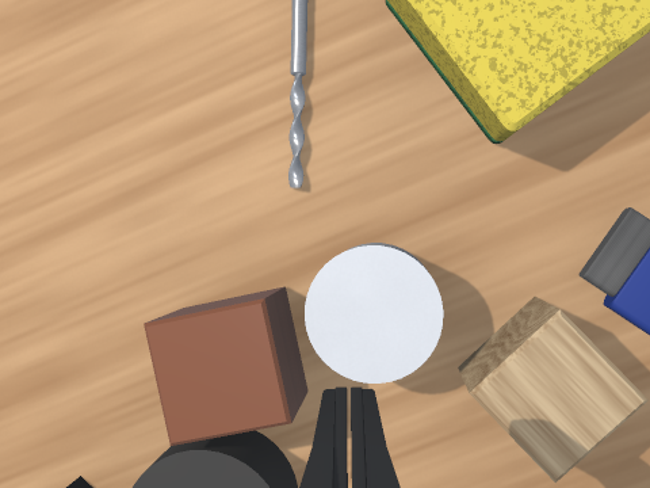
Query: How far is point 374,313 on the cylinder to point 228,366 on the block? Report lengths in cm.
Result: 4.6 centimeters
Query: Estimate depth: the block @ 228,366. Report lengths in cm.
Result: 18.4 centimeters
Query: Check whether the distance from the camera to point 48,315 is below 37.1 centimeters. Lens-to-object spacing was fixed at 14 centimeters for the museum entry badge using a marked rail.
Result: yes
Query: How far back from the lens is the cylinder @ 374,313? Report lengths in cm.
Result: 18.9 centimeters
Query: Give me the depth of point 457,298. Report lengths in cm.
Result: 21.3 centimeters
